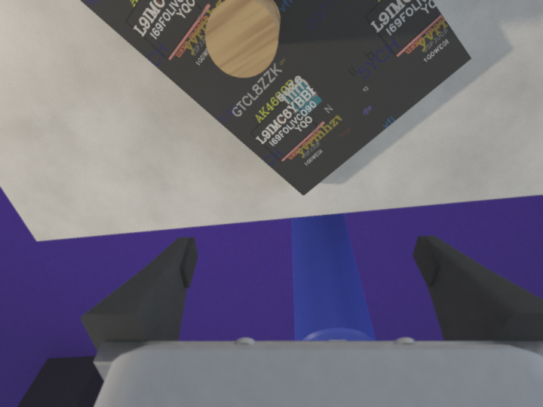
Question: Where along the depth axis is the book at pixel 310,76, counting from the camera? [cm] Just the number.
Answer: 20.7

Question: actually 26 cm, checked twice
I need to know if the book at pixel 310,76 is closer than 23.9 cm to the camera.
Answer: nope

